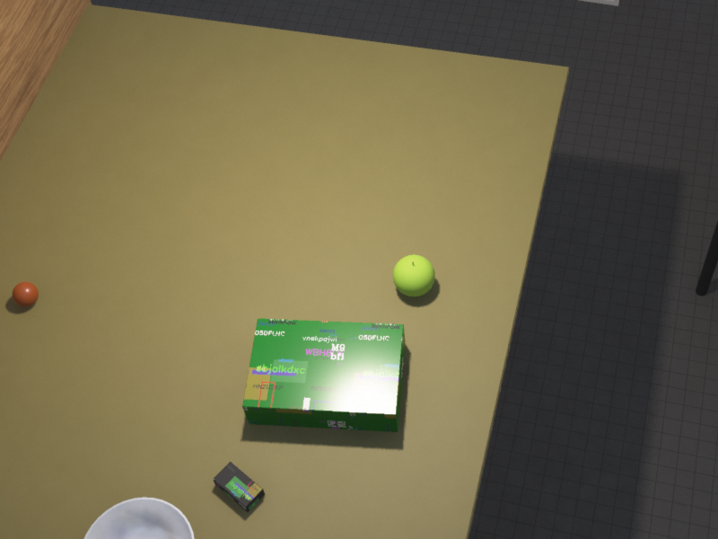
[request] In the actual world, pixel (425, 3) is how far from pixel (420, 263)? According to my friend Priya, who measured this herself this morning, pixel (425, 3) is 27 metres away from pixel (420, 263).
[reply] 27 metres can't be right. It looks like about 1.72 metres.
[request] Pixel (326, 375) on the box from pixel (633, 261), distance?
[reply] approx. 1.29 metres
